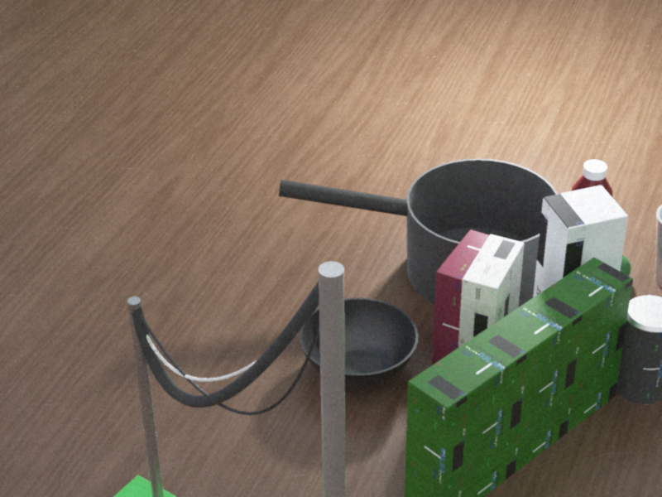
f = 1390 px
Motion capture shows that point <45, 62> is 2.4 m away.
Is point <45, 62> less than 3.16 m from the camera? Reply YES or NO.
YES
